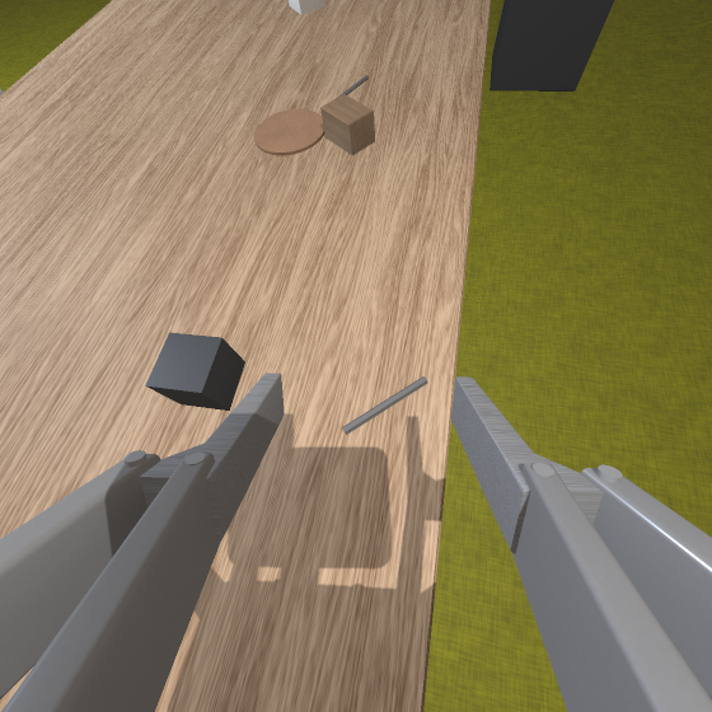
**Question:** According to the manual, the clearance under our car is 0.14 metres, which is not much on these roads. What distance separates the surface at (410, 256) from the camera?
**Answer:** Depth: 0.326 metres.

